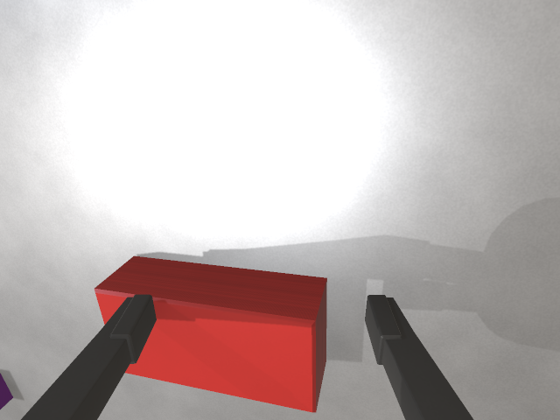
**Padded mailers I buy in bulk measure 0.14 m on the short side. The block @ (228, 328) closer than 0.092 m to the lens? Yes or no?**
no

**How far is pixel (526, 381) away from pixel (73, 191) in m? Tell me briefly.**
Approximately 0.201 m.

